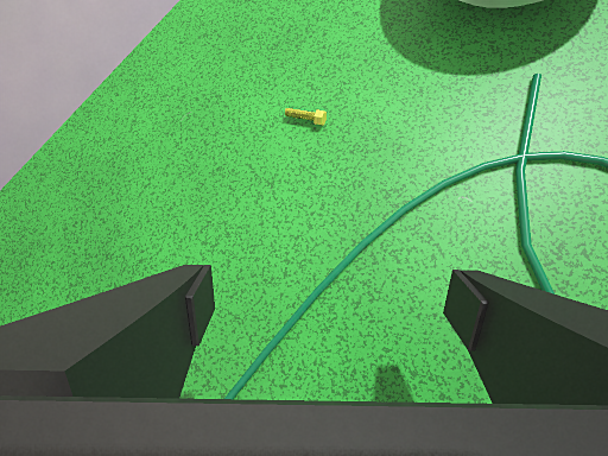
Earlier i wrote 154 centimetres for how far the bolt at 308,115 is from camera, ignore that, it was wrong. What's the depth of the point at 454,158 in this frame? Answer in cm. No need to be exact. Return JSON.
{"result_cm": 16}

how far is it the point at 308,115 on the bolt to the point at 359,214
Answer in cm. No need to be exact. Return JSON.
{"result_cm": 7}

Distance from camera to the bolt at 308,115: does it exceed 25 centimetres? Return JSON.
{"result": false}

